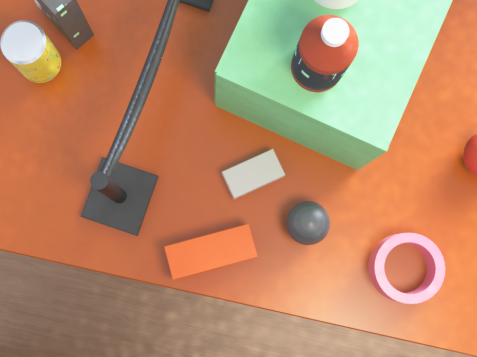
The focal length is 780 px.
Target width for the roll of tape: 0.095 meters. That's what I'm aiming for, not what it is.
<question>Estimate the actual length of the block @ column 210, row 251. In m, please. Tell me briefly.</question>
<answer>I make the block @ column 210, row 251 about 0.129 m.</answer>
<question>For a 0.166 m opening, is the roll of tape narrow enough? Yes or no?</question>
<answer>yes</answer>
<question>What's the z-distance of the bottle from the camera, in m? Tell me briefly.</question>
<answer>The depth is 0.901 m.</answer>
